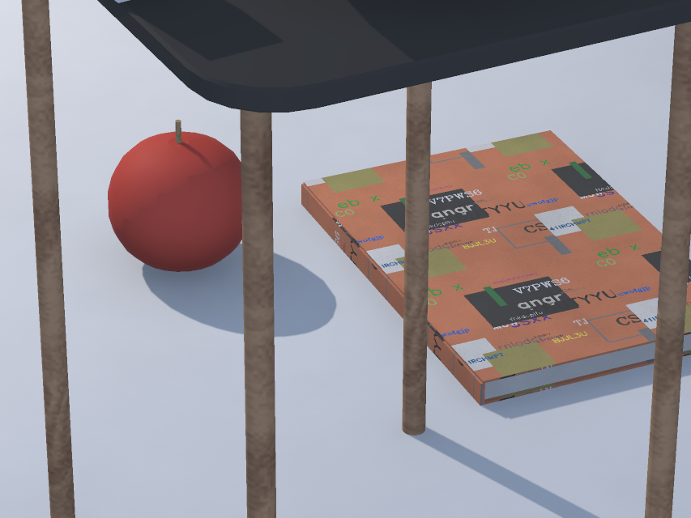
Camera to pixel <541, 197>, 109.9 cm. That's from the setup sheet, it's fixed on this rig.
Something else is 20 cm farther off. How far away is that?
129.9 cm.
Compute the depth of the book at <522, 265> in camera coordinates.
105.6 cm.
